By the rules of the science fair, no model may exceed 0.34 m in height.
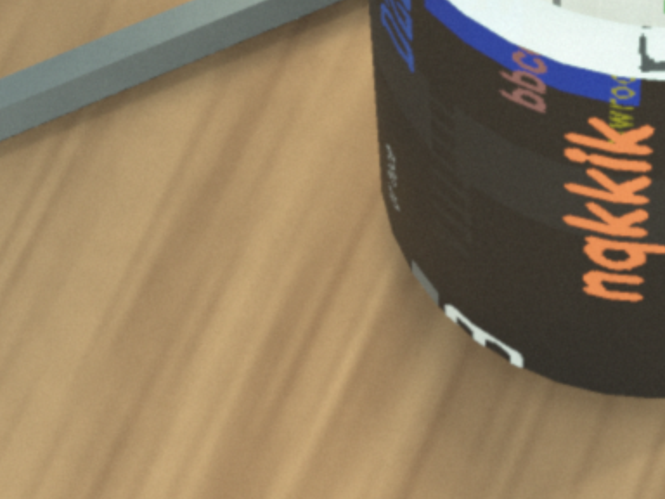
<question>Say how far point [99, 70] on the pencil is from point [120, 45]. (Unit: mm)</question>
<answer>5 millimeters</answer>
